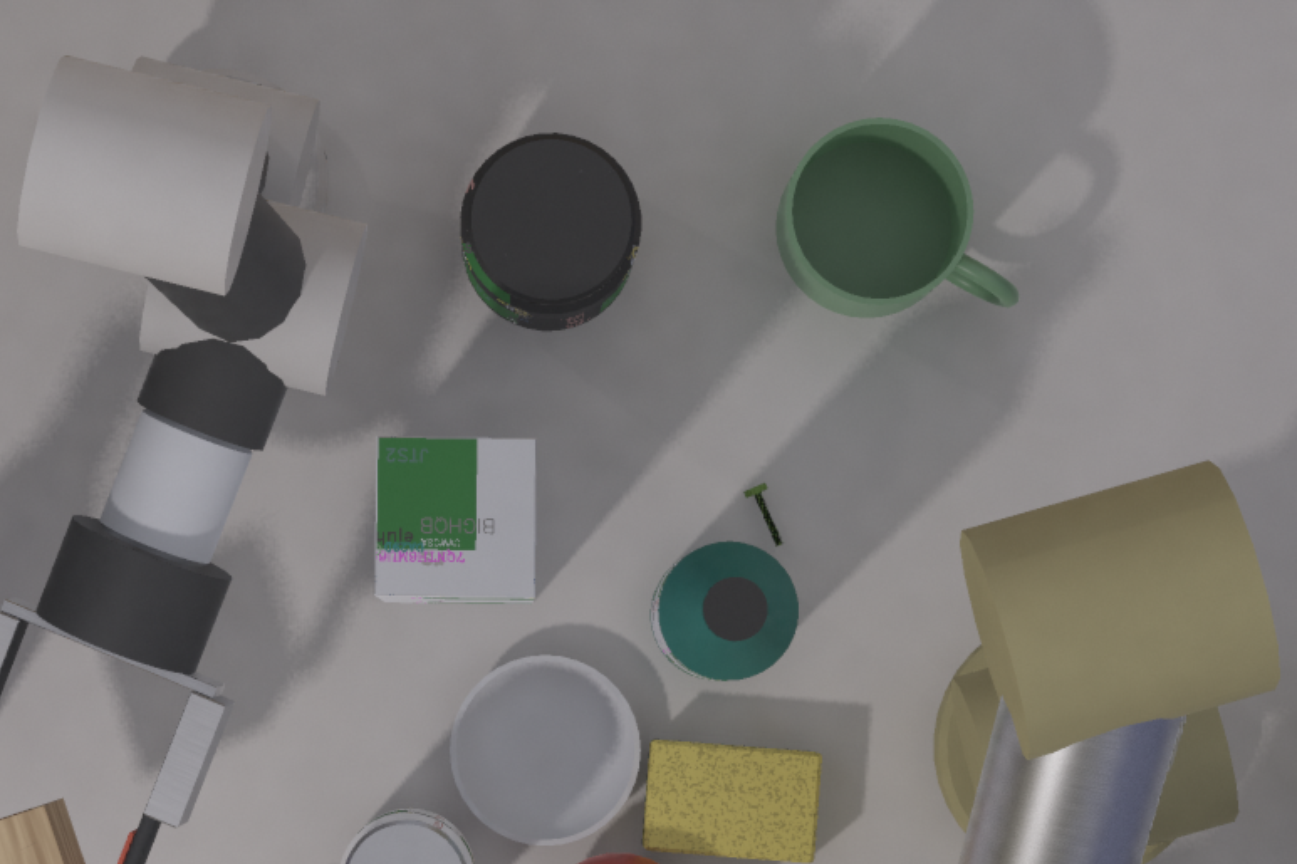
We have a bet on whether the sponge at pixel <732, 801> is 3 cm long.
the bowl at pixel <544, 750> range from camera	234 cm
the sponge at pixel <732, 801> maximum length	9 cm
